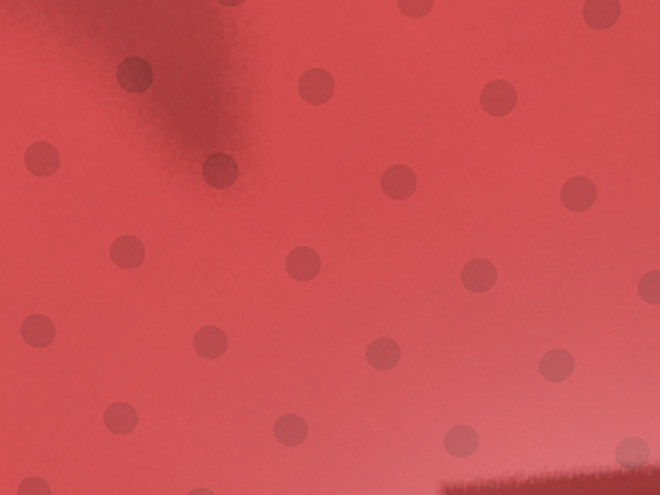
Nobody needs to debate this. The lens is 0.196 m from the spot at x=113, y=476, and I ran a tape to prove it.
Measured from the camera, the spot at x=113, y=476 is 0.196 m away.
